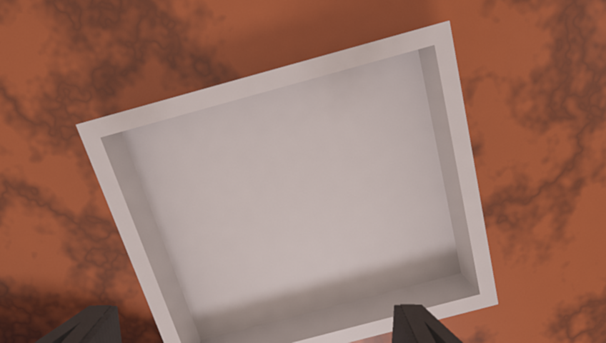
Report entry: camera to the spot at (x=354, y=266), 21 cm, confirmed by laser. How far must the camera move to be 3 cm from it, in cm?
18
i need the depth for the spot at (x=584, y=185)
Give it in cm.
20.8
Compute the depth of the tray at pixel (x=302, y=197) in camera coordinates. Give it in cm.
20
